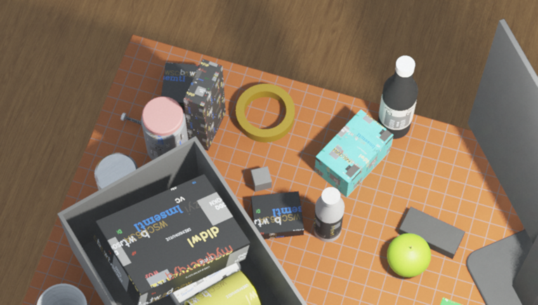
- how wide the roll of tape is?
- 10 cm
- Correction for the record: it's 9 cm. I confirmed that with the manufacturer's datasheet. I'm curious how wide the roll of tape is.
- 9 cm
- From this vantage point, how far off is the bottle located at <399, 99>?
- 197 cm
